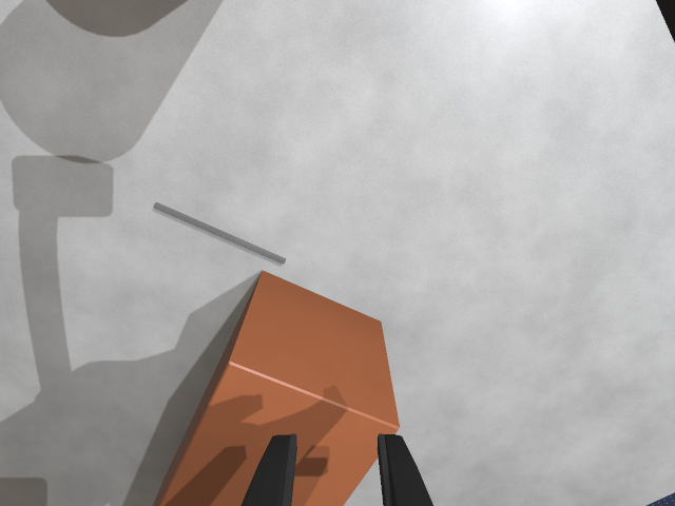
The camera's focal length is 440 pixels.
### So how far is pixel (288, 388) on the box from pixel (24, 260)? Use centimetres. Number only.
19

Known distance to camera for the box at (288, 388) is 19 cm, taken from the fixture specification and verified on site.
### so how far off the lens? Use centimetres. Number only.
19

